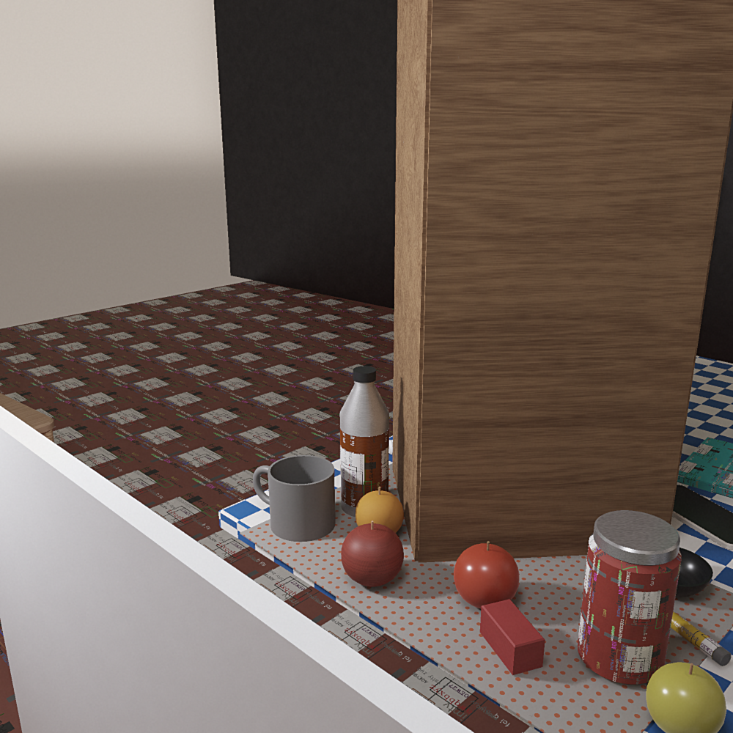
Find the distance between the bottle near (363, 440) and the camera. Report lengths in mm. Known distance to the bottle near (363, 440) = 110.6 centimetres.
1106 mm

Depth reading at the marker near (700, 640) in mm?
Approx. 861 mm

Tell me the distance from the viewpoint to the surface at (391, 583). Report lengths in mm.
Approx. 990 mm

